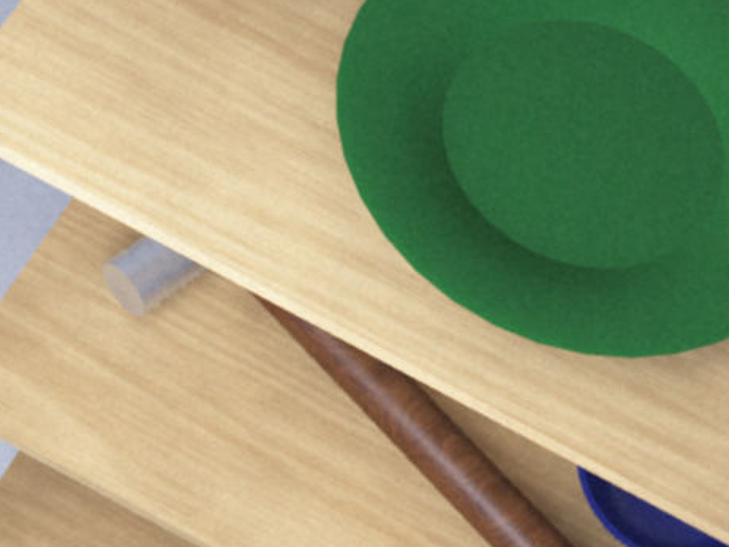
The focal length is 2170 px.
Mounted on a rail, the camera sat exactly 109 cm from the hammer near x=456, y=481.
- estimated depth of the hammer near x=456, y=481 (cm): 109
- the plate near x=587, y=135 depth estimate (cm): 90.9
